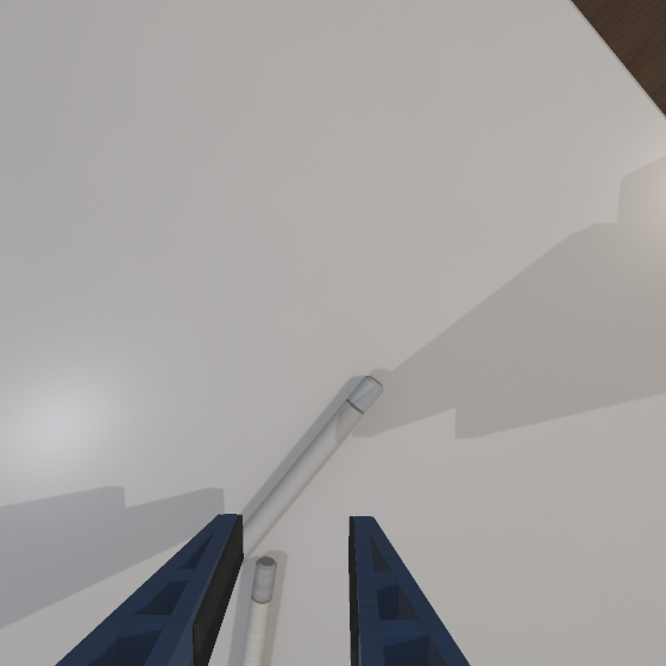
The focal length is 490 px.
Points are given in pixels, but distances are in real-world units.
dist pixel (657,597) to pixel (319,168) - 7 in
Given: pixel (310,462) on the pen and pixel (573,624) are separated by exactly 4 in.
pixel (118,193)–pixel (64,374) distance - 2 in
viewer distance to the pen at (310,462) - 6 in
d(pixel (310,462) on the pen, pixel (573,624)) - 4 in
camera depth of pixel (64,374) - 6 in
